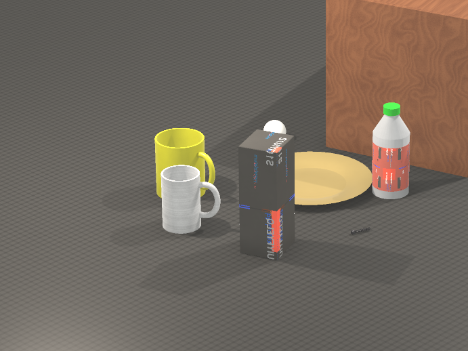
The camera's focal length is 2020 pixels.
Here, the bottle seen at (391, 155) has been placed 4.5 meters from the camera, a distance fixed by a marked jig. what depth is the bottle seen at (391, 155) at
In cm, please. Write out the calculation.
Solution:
Distance from the camera = 450.0 cm (as stated)
There's nothing to calculate: the depth is 450.0 cm.
